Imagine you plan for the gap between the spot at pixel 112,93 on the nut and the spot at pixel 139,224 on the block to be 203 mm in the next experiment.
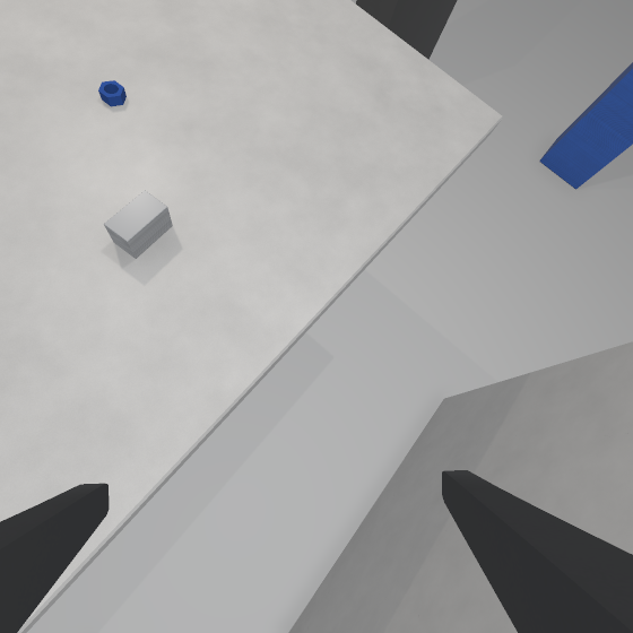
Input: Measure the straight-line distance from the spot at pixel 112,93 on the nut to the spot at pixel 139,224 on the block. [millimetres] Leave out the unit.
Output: 168
